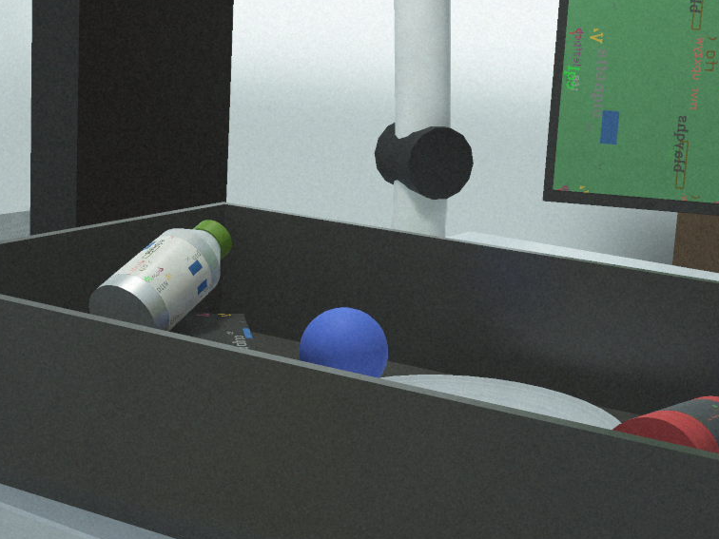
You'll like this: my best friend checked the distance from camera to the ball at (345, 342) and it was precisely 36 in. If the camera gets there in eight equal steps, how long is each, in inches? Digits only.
4.5
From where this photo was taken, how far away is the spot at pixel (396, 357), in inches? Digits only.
43.6
